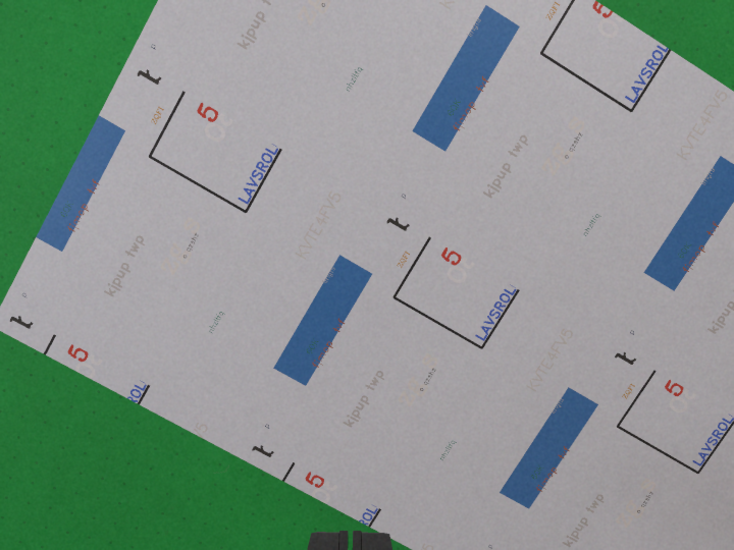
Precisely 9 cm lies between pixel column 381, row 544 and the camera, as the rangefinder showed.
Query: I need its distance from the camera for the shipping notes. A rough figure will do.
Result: You said it's 9 cm.
